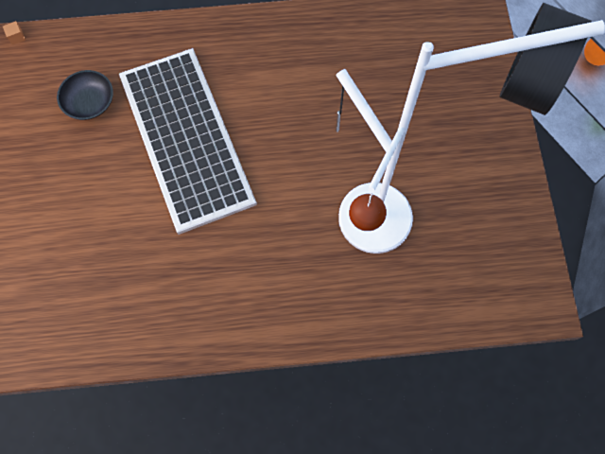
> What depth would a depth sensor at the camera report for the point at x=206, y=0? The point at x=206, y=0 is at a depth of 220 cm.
220 cm.
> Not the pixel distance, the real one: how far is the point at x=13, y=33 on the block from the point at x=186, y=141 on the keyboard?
35.4 cm.
